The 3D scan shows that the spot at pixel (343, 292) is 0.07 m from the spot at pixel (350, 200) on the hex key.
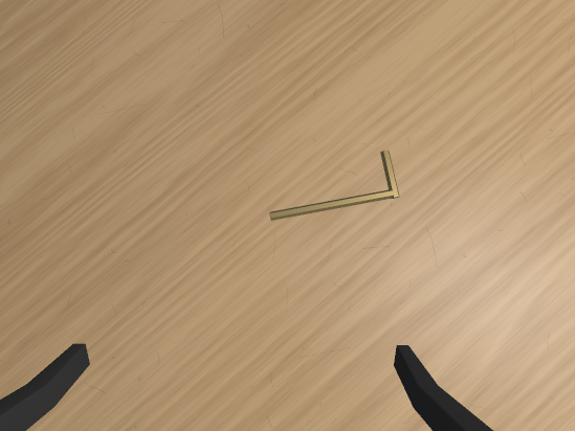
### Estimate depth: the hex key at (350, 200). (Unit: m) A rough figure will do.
About 0.23 m.

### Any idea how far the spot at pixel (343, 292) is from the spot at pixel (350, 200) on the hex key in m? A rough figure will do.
0.07 m.

